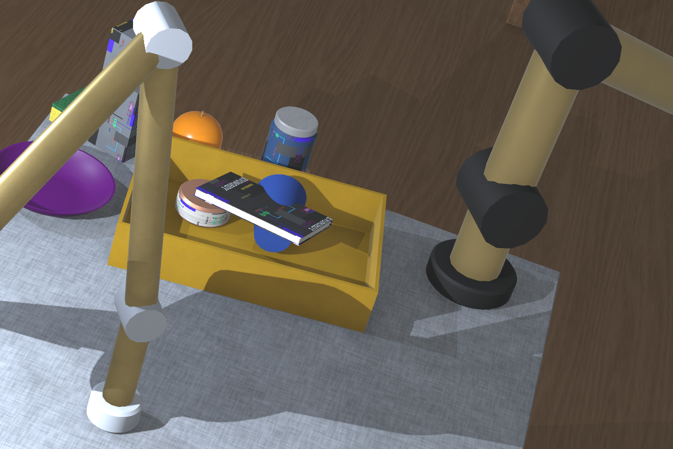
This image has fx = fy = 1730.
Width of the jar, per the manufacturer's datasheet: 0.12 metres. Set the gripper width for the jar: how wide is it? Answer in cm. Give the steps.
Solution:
Actual span = 12.0 cm (your figure)
Answer: 12.0 cm
